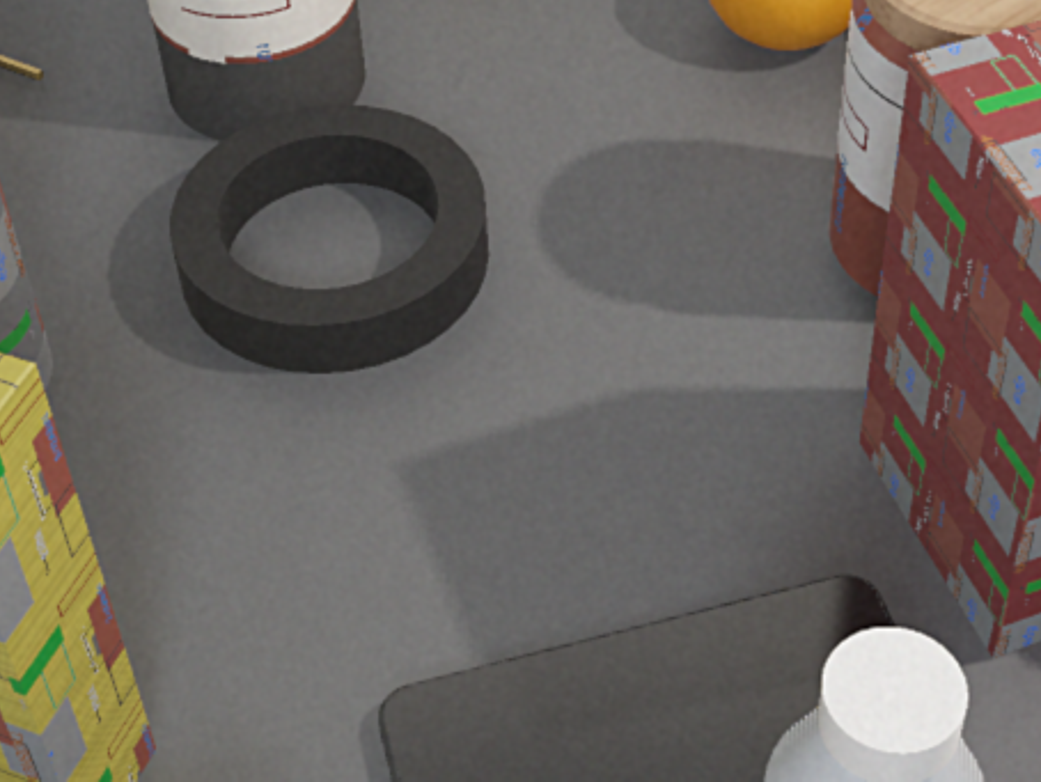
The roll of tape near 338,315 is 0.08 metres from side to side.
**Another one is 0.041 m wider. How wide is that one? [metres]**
That comes to 0.121 m.

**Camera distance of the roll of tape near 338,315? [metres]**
The roll of tape near 338,315 is at a depth of 0.489 m.

